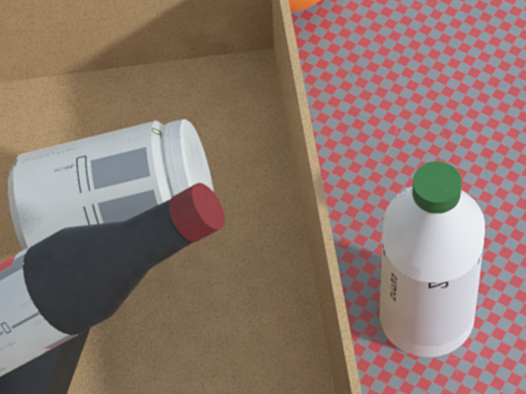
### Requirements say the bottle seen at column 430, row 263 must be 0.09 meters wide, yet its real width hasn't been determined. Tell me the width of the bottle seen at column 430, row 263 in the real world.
I'd put it at 0.06 meters.

